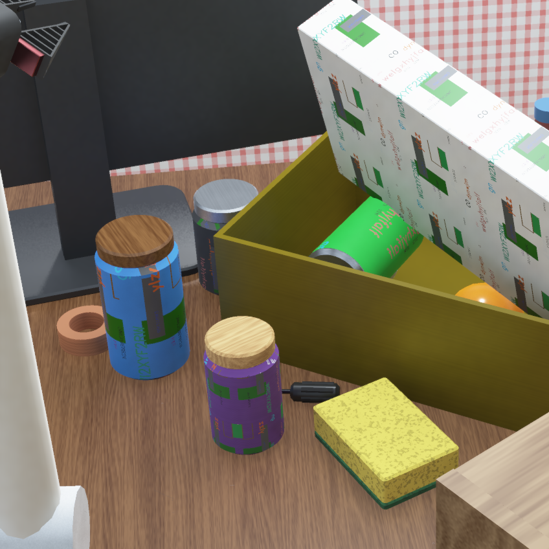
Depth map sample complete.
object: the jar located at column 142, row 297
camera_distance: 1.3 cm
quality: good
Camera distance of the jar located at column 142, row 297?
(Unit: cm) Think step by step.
1.3 cm can't be right, so I'll go by the picture.
Actual span ≈ 7.0 cm
Edges: (101, 303), (183, 291)
Span in pixels = √((183 − 101)² + (303 − 291)²) = 83 px
Focal length ≈ 1530 px
Depth = focal length × actual span ÷ span in pixels = 1530 × 7.0 ÷ 83 = 129.0 cm
